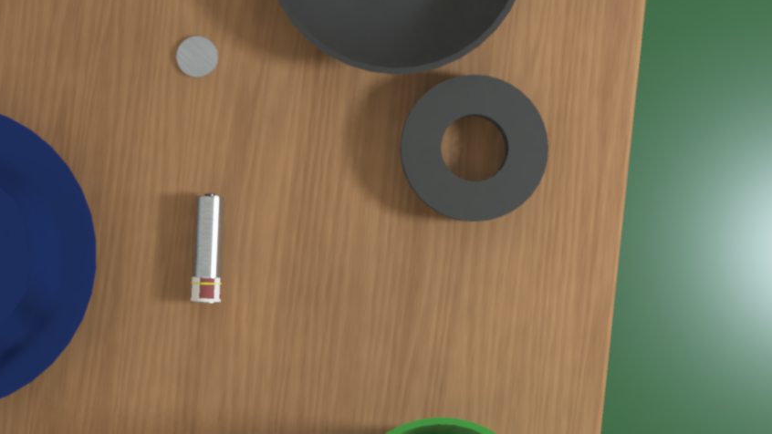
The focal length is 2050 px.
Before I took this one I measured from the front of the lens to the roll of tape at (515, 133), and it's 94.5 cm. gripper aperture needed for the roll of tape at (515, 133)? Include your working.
Depth = 94.5 cm (as stated)
Endpoints: (400, 148), (547, 148)
Apparent size = 547 - 400 = 147 px
Actual size = depth · apparent size / focal length = 94.5 · 147 / 2050 = 6.8 cm
